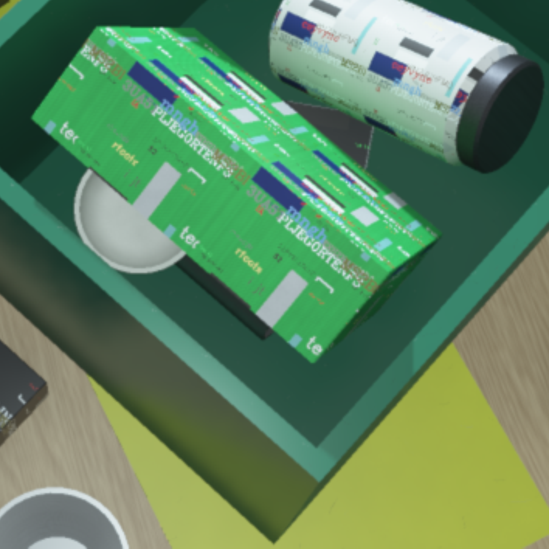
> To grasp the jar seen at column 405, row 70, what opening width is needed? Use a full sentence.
Measured across, the jar seen at column 405, row 70 comes to 7.4 cm.
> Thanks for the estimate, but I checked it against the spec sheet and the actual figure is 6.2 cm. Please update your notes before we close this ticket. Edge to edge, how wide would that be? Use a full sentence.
In reality, the jar seen at column 405, row 70 is 6.2 cm wide.
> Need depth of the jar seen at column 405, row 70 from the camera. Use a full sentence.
The jar seen at column 405, row 70 has a depth from the camera of 75.3 cm.
